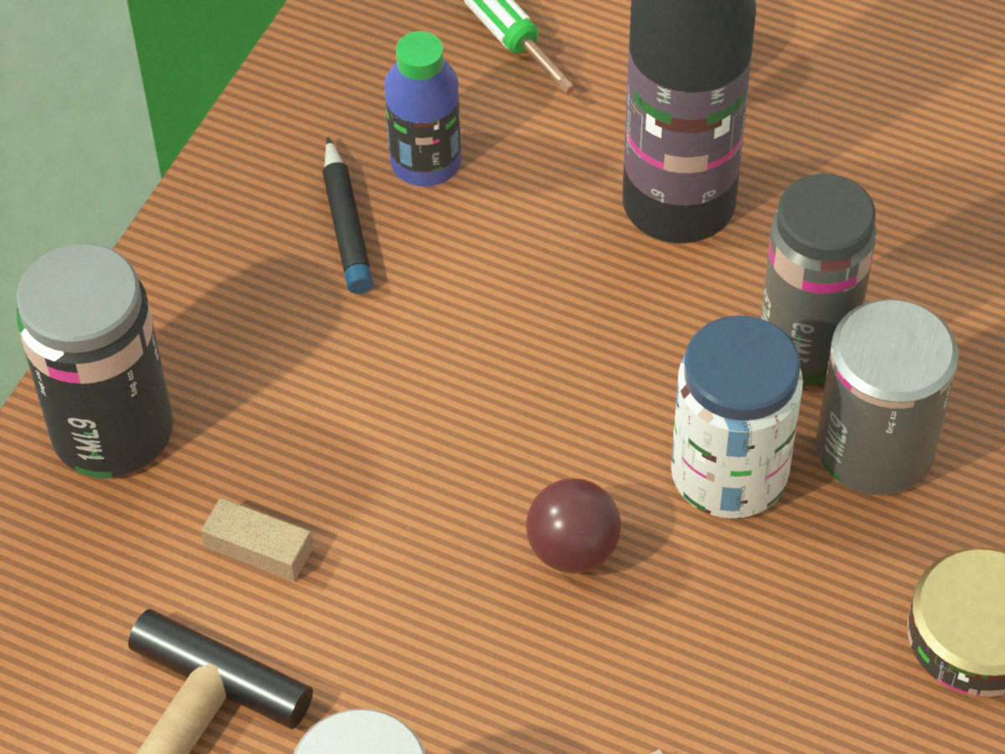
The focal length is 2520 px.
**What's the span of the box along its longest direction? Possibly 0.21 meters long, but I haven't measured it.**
That's around 0.07 meters.

